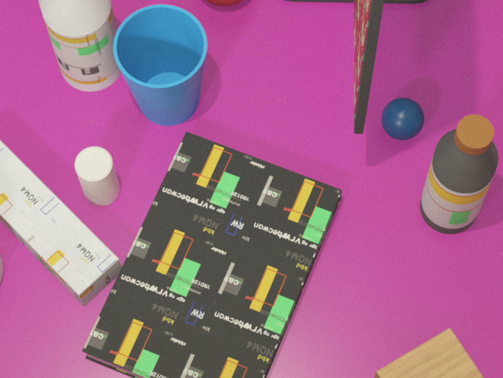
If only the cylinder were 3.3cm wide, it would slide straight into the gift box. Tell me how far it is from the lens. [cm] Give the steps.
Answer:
Actual size ≈ 3.3 cm
Edge pixels: (80, 182), (115, 170)
Size in the image = sqrt((115 - 80)^2 + (182 - 170)^2) = 37 px
Focal length ≈ 1310 px
Depth = focal length * actual size / size in the image = 1310 * 3.3 / 37 = 116.8 cm
